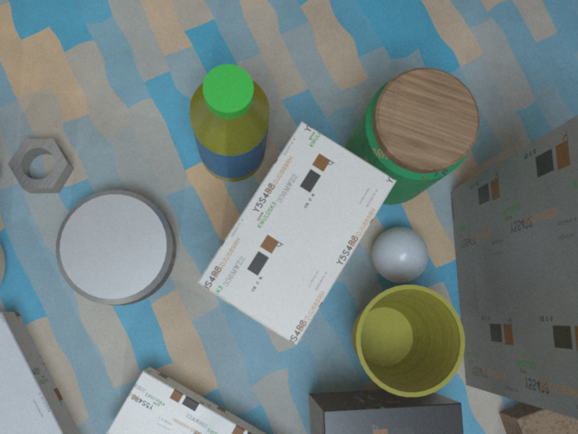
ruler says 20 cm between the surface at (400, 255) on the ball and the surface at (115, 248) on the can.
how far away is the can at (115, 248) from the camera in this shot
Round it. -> It's 47 cm away.
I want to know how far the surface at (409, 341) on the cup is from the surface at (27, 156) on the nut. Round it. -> 31 cm
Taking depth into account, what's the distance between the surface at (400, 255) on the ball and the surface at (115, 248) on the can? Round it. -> It's 20 cm, as stated.
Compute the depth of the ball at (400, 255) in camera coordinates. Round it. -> It's 47 cm away.
